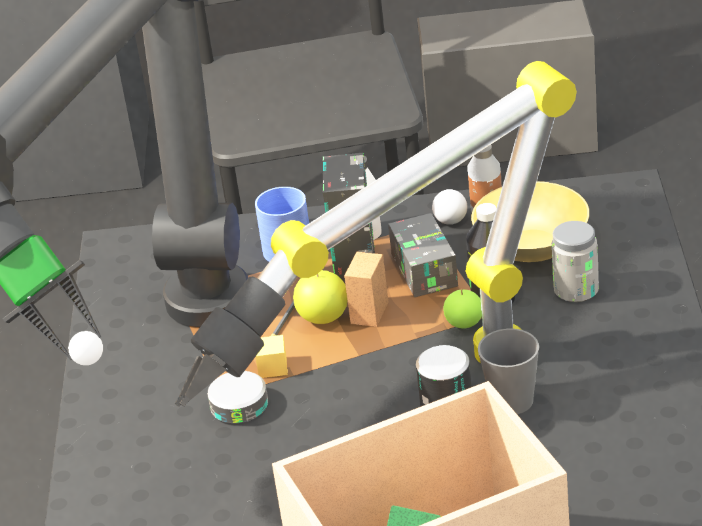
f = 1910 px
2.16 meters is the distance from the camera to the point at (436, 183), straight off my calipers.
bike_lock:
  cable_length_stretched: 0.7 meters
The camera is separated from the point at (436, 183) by 2.16 meters.
